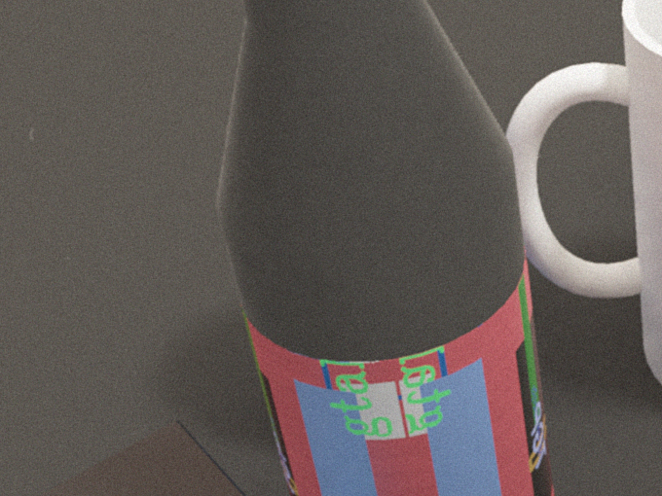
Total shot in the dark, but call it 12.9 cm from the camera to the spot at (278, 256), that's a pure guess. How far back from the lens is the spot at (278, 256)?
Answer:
27 cm
